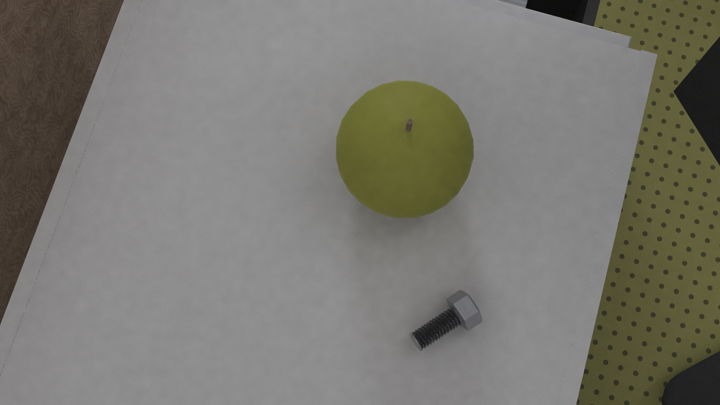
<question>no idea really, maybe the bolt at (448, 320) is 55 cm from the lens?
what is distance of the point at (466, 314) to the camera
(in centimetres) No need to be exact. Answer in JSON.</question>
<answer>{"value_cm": 48}</answer>
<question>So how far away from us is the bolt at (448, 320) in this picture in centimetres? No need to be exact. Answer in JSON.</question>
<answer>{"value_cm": 48}</answer>
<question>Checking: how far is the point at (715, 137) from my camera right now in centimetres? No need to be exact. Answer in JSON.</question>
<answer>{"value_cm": 66}</answer>
